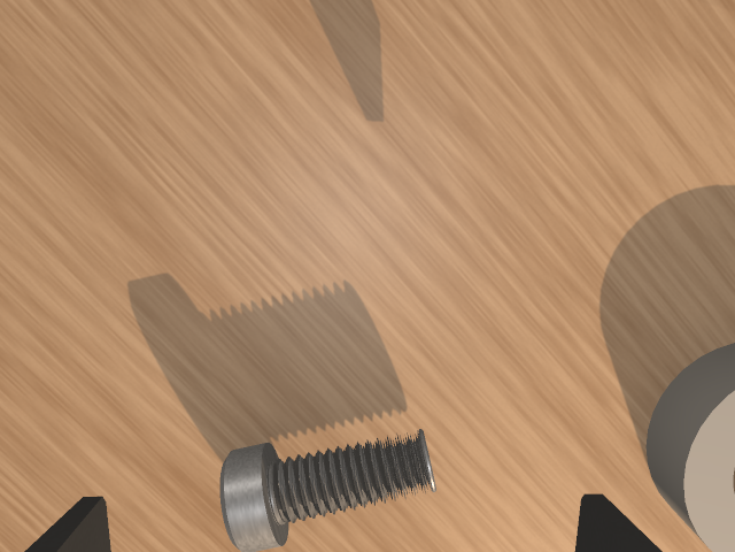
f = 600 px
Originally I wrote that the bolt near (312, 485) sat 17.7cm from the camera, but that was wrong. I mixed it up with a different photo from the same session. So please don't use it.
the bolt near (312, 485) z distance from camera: 14.3cm
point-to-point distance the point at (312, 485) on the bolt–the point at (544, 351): 6.9cm
